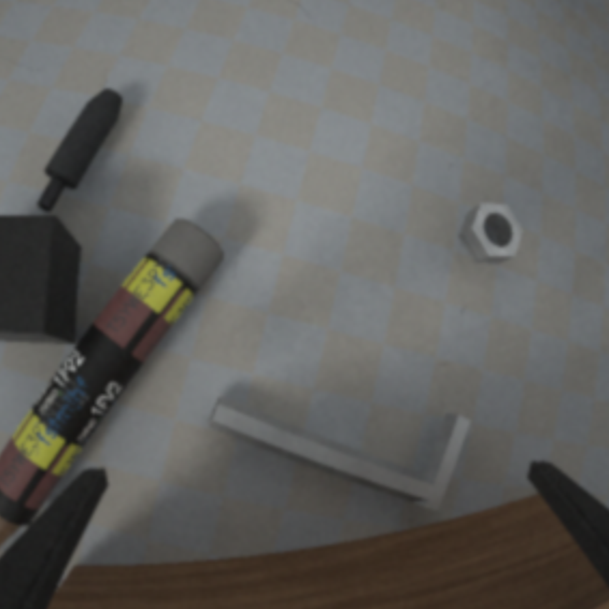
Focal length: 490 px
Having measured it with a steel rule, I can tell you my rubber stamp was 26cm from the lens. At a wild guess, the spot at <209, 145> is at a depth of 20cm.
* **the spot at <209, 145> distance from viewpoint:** 15cm.
